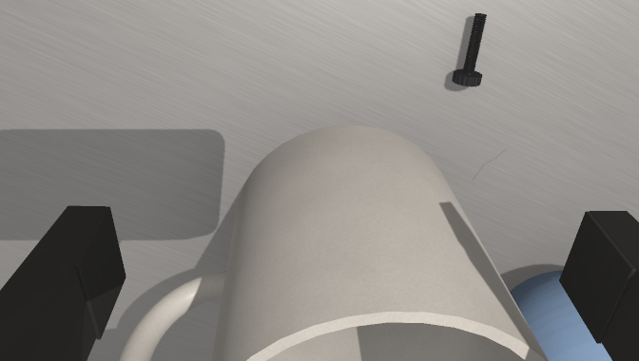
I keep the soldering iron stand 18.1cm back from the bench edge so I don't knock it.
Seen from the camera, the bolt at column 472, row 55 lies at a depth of 17.1cm.
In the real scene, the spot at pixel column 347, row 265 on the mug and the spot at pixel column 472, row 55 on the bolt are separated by 9.3cm, point to point.
